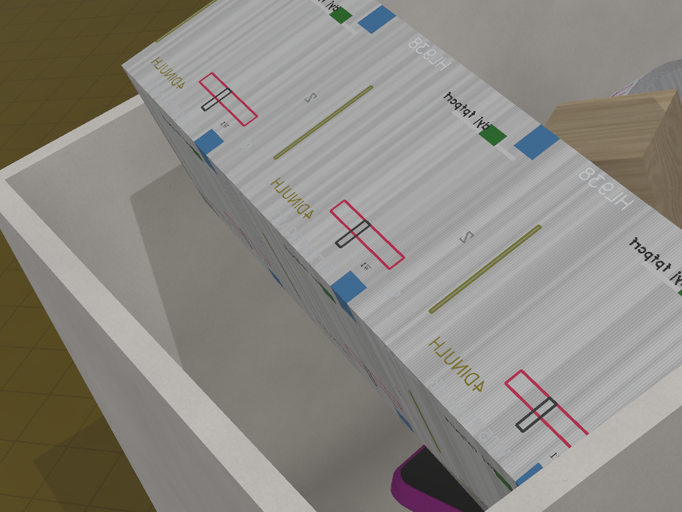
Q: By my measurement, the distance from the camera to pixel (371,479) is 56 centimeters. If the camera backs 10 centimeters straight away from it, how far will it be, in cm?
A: 66 centimeters.
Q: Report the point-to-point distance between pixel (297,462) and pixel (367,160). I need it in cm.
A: 25.2 centimeters.
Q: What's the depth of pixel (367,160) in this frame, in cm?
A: 33.2 centimeters.
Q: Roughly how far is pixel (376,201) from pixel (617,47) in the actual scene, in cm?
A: 27.7 centimeters.
